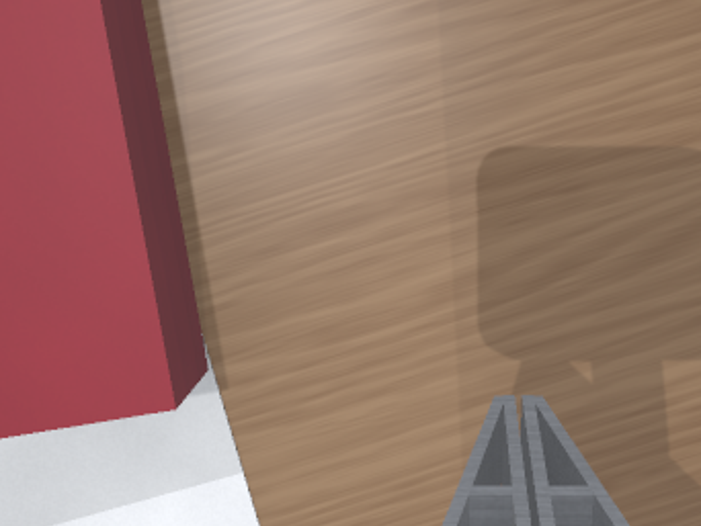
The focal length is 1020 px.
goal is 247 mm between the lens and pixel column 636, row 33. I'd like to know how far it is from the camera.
About 223 mm
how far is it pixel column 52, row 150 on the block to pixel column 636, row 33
About 127 mm
